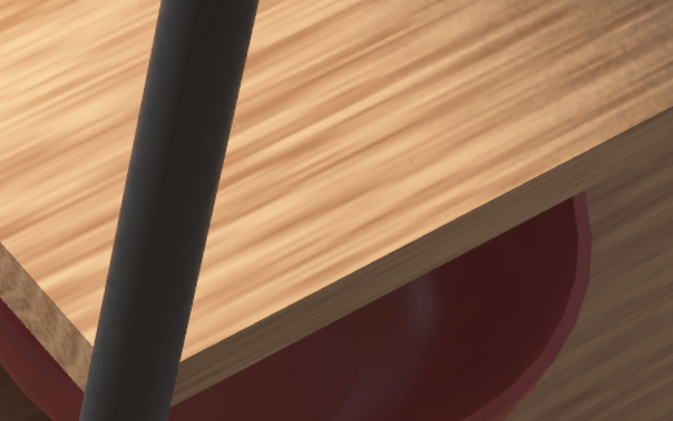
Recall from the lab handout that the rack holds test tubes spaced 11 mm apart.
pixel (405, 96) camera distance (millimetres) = 770
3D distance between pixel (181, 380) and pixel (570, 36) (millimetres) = 101
